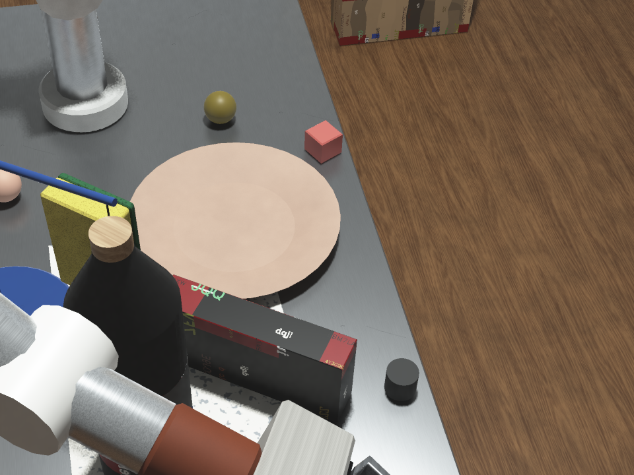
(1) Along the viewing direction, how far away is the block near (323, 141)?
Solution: approx. 119.6 centimeters
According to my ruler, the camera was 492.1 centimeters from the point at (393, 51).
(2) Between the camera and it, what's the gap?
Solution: 492.1 centimeters
